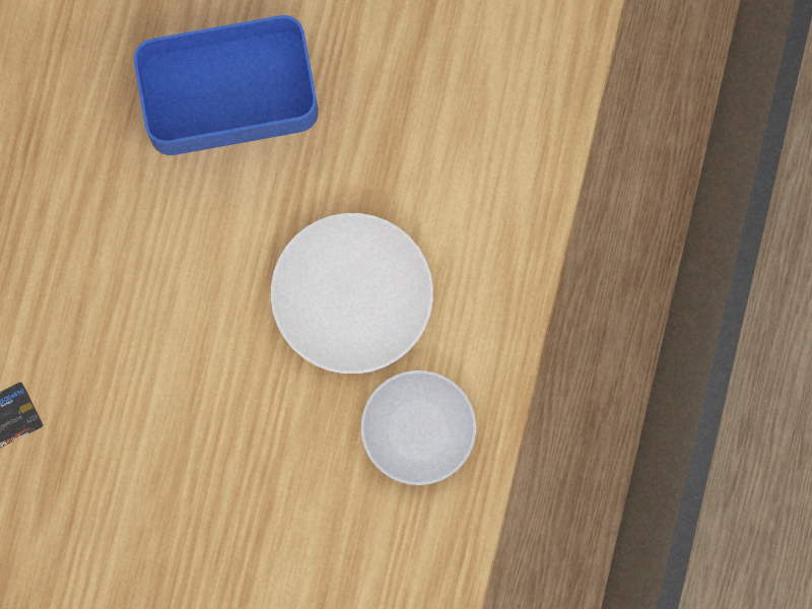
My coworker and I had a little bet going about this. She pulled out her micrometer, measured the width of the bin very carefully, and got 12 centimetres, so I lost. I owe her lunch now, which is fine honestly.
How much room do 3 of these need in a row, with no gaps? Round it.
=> 36 centimetres
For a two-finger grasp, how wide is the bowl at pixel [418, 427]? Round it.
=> Around 11 centimetres
